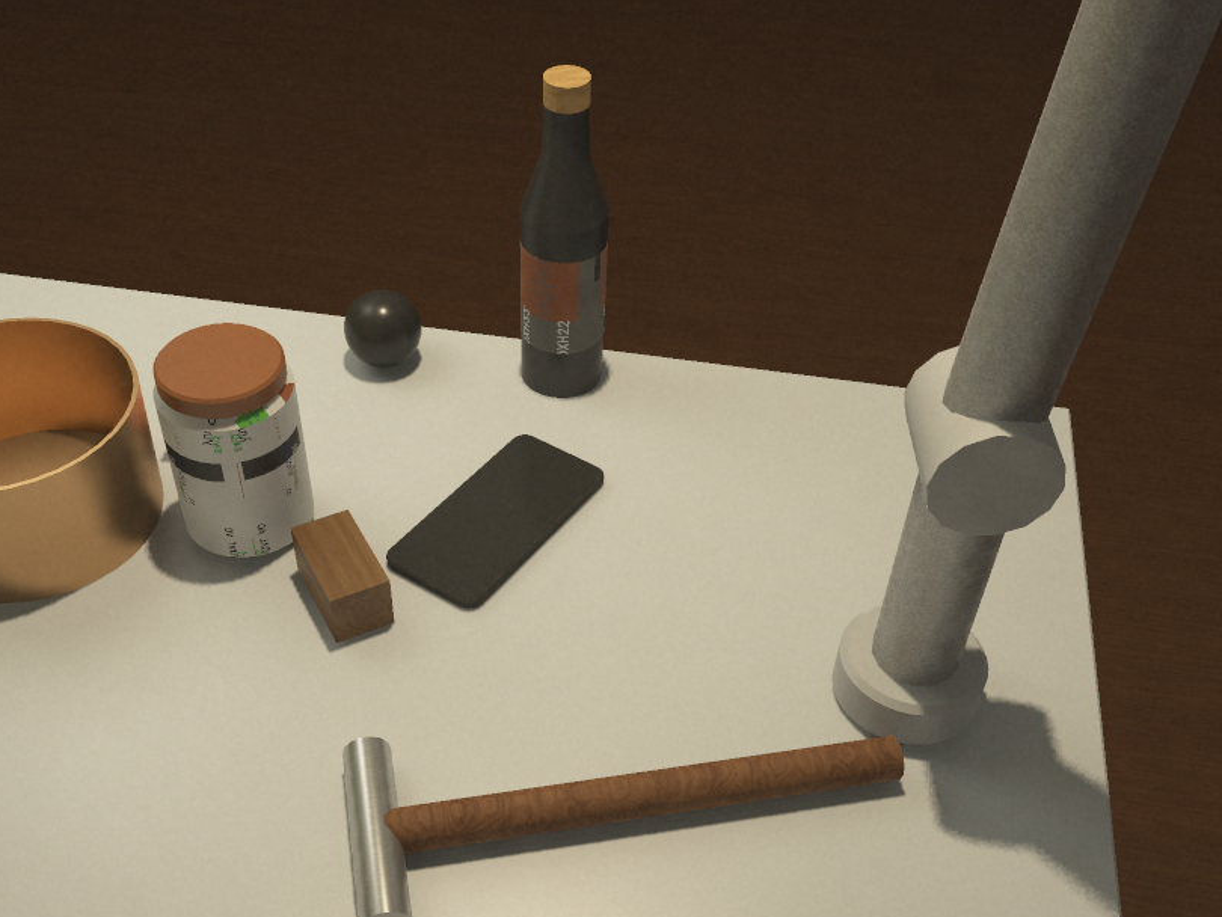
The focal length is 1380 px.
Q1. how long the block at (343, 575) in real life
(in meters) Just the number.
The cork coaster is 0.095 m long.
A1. 0.078

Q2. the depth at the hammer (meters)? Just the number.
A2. 0.73

